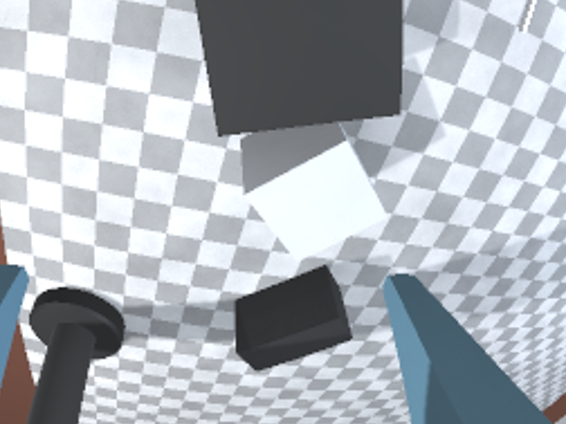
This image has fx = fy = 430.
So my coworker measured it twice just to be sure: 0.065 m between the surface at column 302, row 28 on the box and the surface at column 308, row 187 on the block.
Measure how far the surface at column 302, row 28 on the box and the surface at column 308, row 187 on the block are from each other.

0.065 m

